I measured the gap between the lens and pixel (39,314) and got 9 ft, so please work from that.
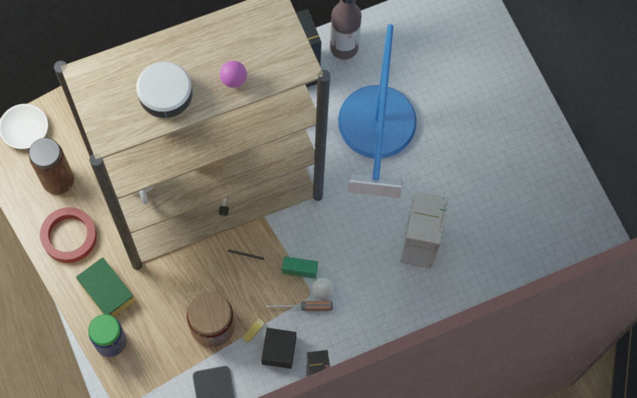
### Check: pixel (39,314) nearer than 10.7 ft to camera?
yes

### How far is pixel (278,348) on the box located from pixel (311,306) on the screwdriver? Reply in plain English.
0.3 ft

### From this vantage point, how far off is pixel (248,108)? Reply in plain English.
The camera is 5.9 ft from pixel (248,108).

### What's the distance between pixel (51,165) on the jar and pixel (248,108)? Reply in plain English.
1.2 ft

